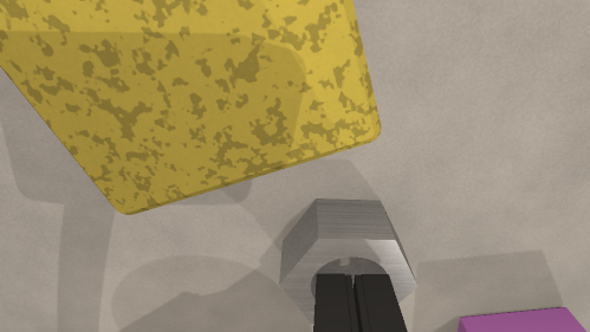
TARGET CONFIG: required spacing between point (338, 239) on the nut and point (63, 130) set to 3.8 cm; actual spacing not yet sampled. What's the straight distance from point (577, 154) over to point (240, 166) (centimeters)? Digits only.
10.6
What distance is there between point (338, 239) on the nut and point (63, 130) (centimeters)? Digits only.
7
